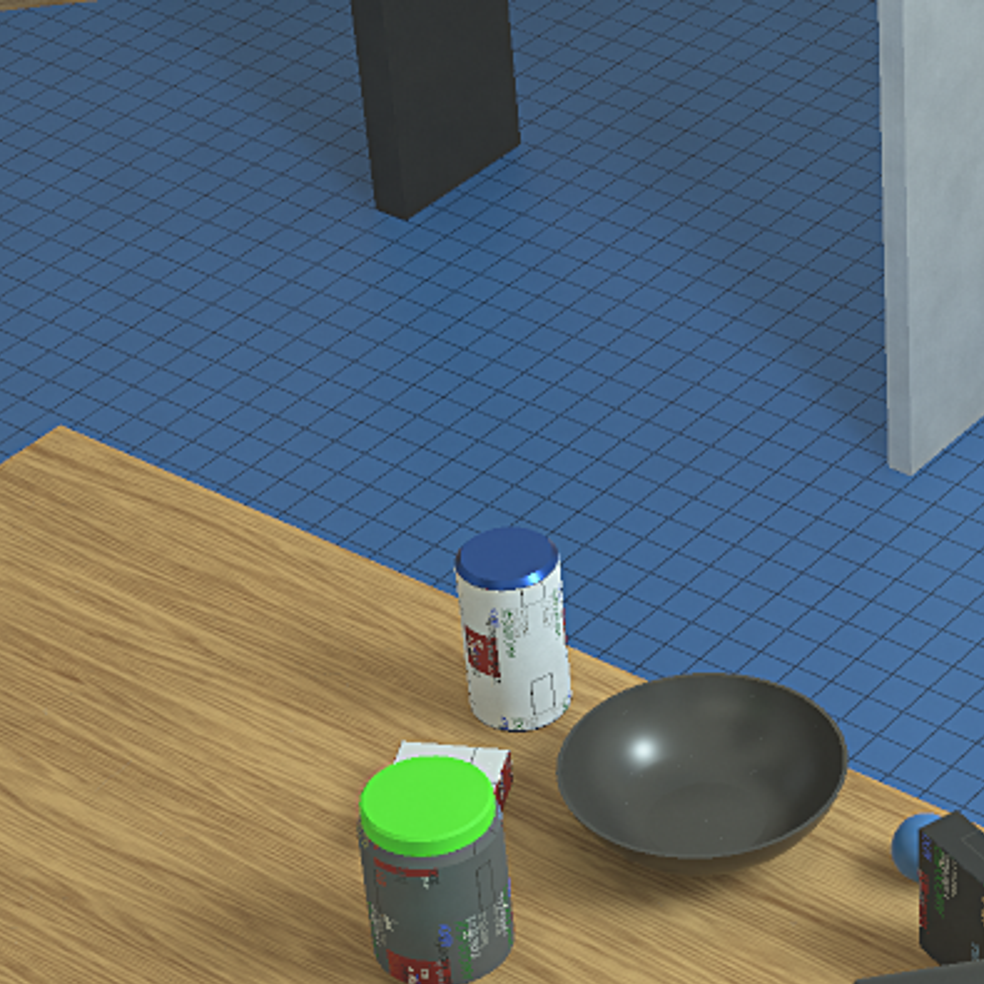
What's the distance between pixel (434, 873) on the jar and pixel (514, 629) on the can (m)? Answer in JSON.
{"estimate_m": 0.25}
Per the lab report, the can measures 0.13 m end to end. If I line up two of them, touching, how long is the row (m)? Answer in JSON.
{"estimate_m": 0.26}
